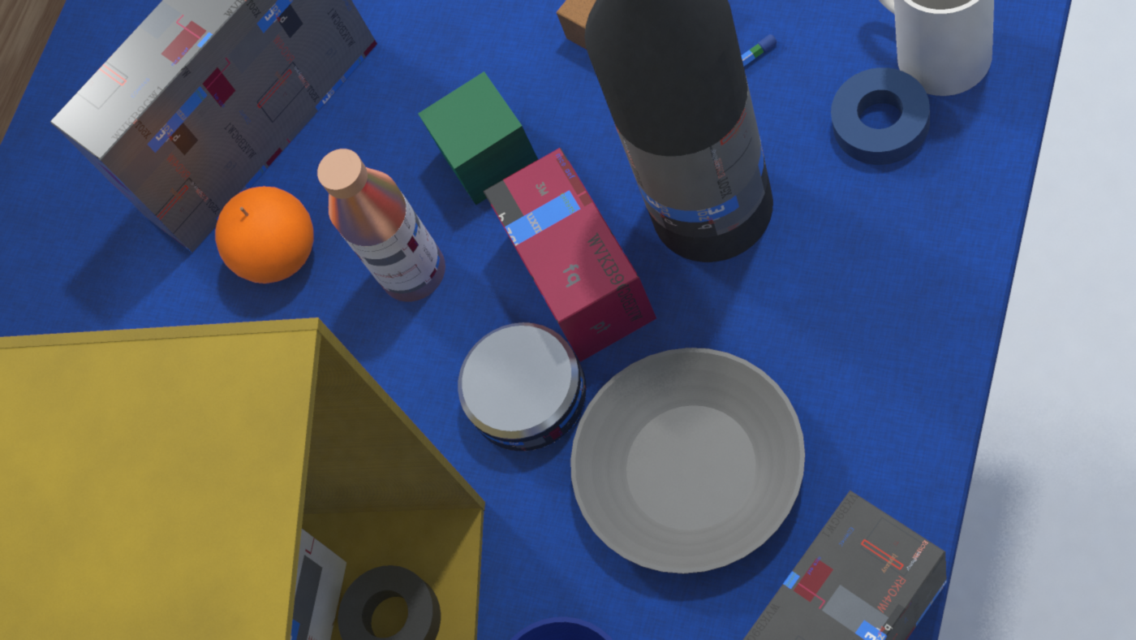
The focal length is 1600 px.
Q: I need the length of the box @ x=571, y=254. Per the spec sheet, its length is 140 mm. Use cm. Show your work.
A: True size ≈ 14.0 cm (from the question)
So the length is 14.0 cm.
